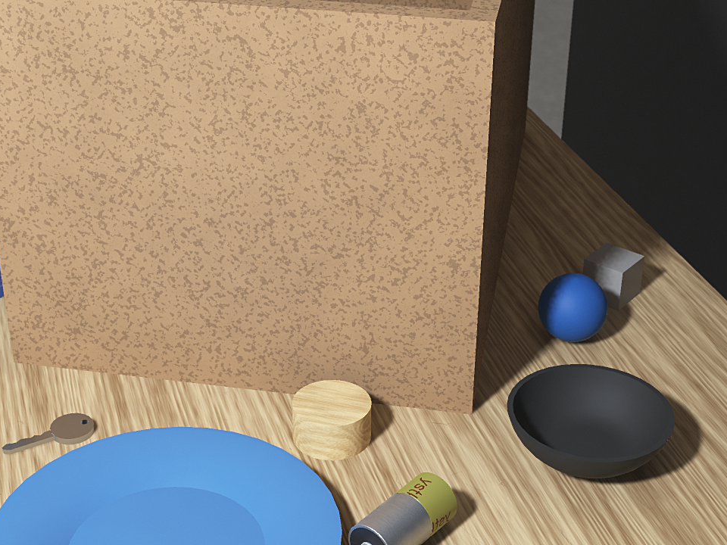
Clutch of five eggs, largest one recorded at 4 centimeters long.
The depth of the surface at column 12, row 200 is 71 centimeters.
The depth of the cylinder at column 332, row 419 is 69 centimeters.
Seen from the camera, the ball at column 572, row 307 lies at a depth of 77 centimeters.
